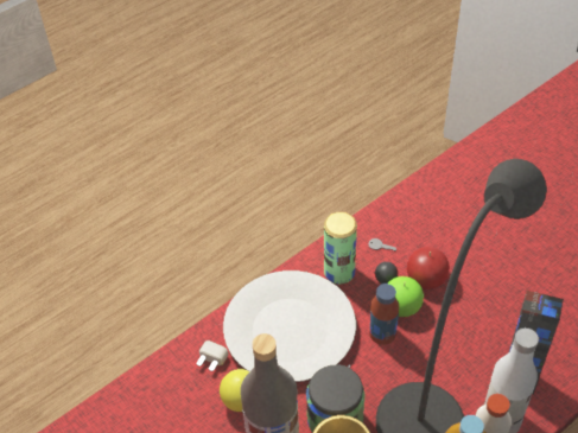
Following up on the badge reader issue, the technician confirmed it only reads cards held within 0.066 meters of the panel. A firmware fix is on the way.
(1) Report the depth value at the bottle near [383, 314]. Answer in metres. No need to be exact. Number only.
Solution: 1.4
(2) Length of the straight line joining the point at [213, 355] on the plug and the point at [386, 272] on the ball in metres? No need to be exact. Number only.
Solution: 0.3
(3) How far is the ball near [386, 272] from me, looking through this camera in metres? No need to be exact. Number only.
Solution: 1.5
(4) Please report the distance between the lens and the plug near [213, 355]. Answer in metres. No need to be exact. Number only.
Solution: 1.5
